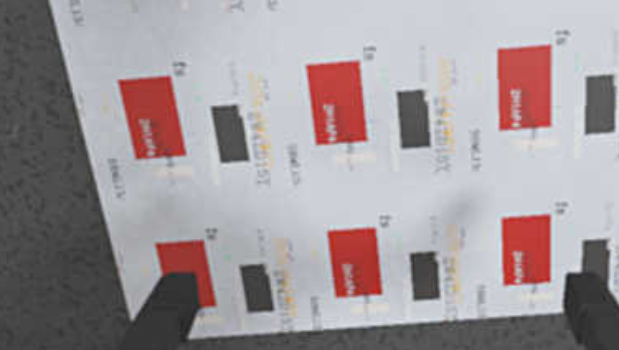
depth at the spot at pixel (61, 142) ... 27.8 centimeters.
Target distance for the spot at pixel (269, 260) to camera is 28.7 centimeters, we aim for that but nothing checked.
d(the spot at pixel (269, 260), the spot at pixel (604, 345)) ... 16 centimeters.
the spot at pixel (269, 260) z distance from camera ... 29.4 centimeters.
